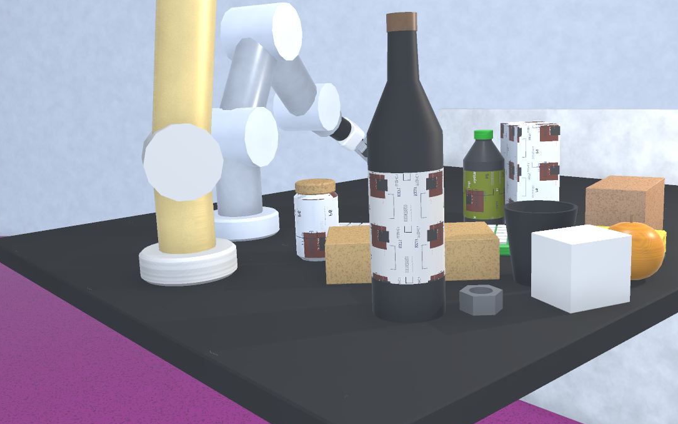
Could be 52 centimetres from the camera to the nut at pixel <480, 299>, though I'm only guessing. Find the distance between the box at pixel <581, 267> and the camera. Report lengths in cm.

About 69.1 centimetres.

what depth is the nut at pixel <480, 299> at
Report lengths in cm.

About 69.8 centimetres.

